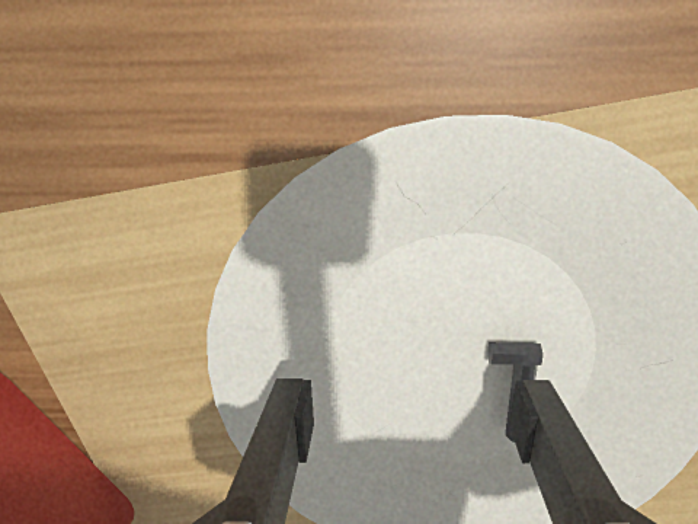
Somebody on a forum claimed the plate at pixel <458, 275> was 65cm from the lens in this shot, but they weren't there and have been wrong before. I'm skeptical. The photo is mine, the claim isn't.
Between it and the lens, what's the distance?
15.1cm.
